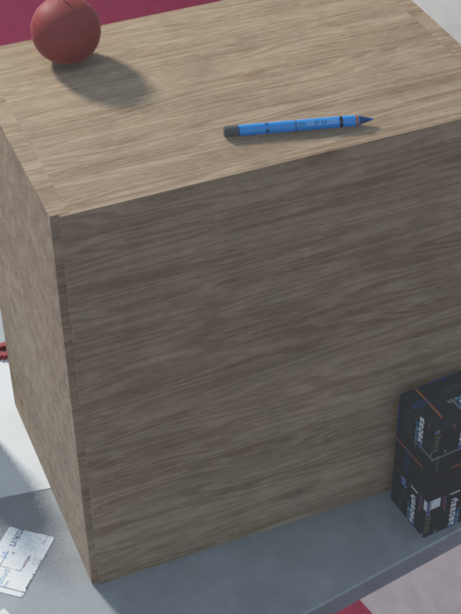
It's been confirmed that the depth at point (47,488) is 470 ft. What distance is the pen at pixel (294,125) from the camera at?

Roughly 4.1 ft.

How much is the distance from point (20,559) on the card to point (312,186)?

Roughly 1.8 ft.

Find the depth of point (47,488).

About 5.2 ft, going by the photo. Is 470 ft a typo?

